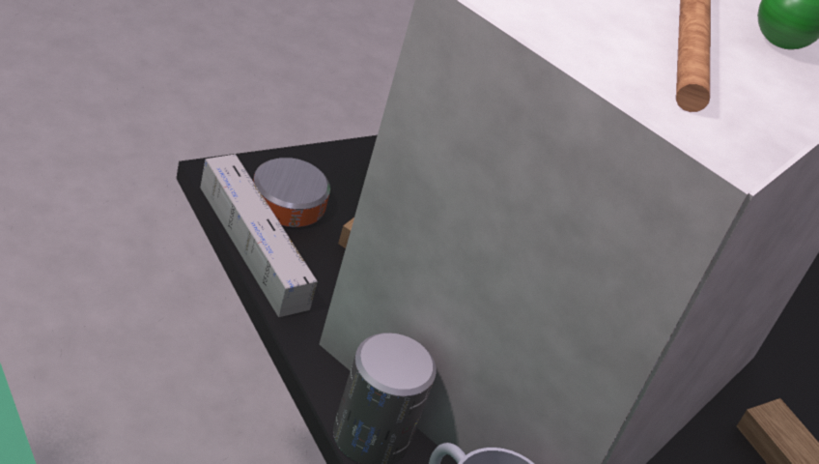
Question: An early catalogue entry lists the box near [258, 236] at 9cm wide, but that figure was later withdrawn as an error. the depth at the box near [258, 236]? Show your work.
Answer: Physical size ~ 5.2 cm
Endpoints: (237, 246), (278, 221)
Apparent size = sqrt((278 - 237)**2 + (246 - 221)**2) = 48 px
Focal length ~ 1270 px
Depth = focal length * physical size / apparent size = 1270 * 5.2 / 48 = 137.6 cm
